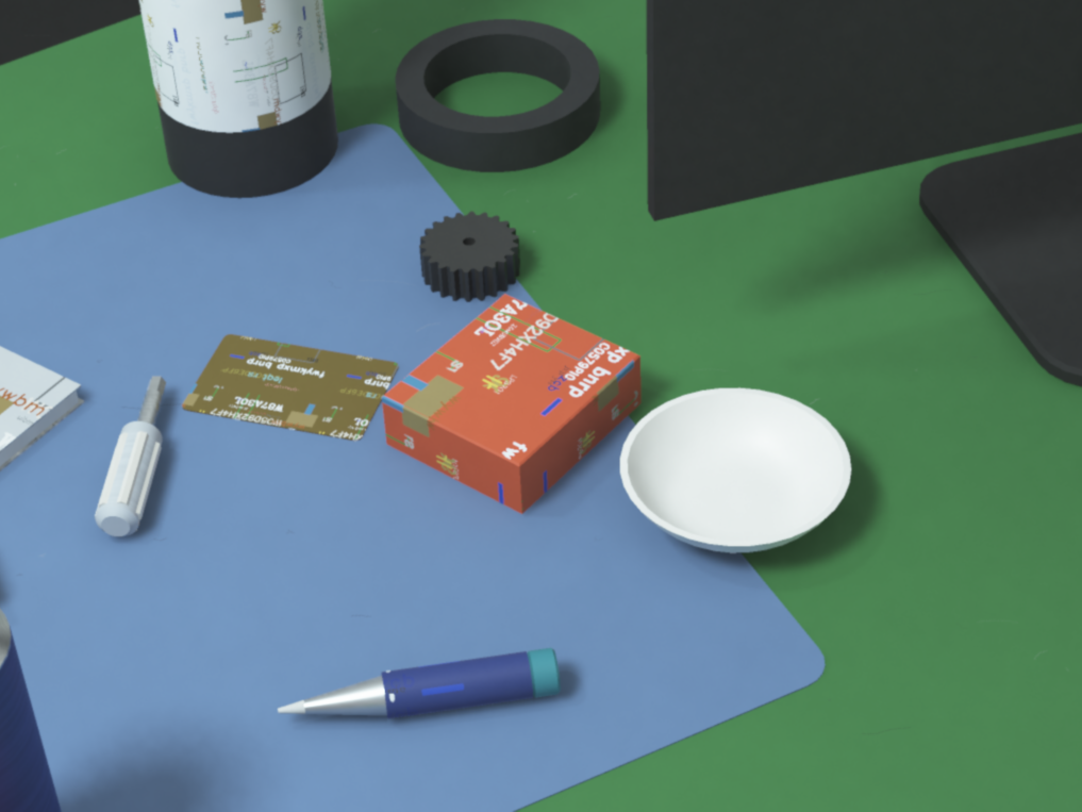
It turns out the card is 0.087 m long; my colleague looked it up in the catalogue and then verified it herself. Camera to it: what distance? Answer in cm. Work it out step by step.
Real span ≈ 8.7 cm (your figure)
Endpoints: (202, 371), (380, 402)
Span in the image = sqrt((380 - 202)^2 + (402 - 371)^2) = 181 px
Focal length ≈ 2290 px
Distance = focal length * real span / span in the image = 2290 * 8.7 / 181 = 110.1 cm
